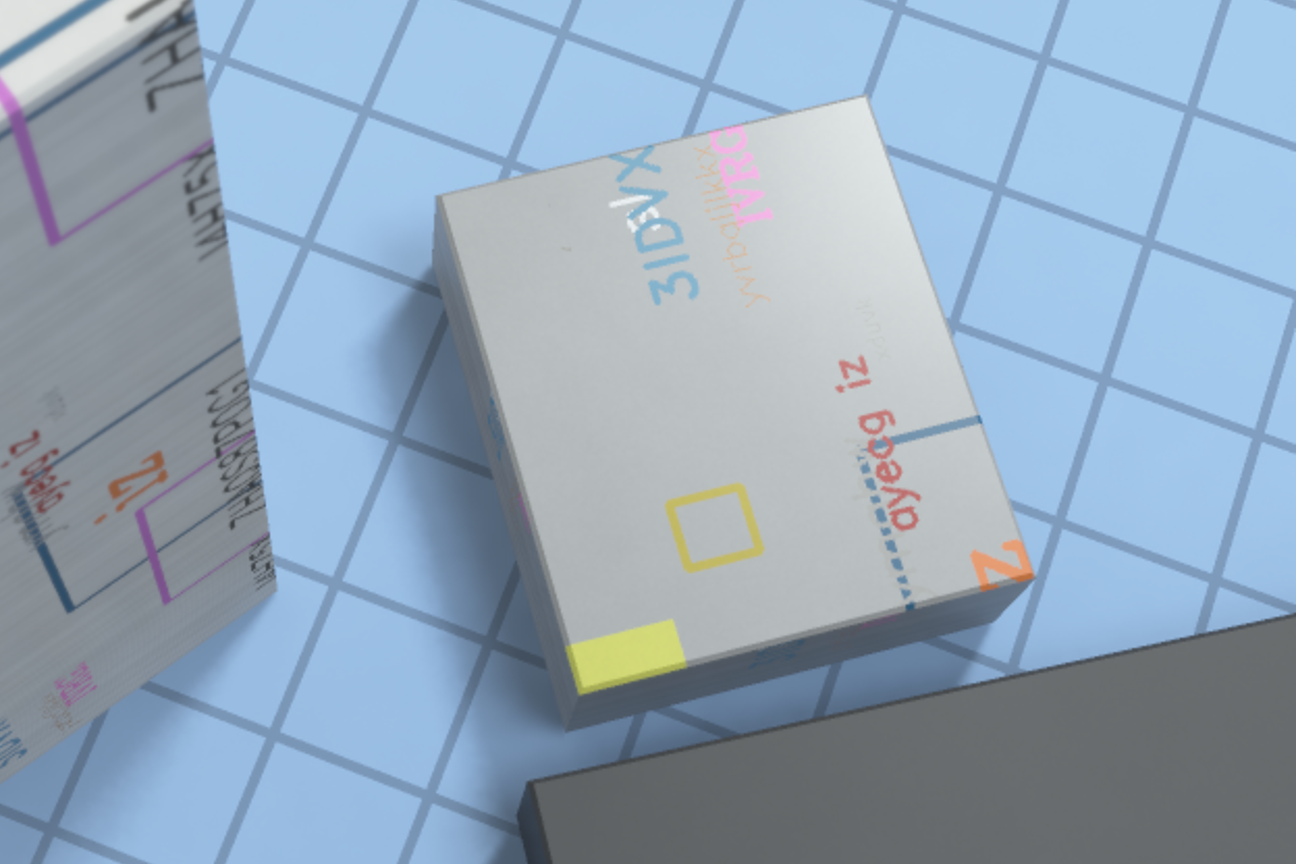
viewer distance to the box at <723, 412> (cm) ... 40.2
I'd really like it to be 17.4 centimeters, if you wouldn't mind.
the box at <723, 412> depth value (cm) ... 40.2
